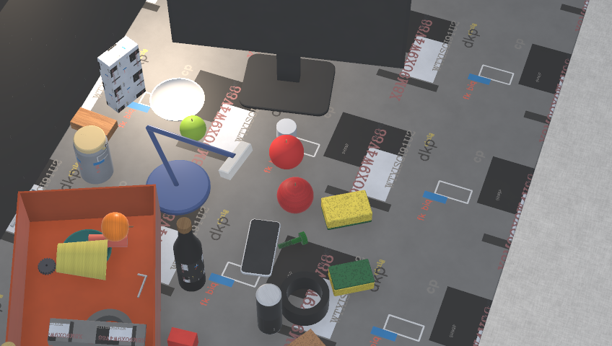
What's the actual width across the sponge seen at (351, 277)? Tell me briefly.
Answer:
I'd put it at 0.07 m.
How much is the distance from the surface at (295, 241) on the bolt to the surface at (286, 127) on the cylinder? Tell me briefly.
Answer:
approx 0.3 m
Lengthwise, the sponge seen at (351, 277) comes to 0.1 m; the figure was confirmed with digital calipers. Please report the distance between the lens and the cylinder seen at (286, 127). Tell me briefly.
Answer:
The camera is 3.03 m from the cylinder seen at (286, 127).
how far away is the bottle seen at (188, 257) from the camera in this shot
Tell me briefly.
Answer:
It's 2.68 m away.
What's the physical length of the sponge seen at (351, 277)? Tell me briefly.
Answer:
0.1 m end to end.
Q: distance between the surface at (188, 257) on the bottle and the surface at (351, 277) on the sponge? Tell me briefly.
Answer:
0.39 m
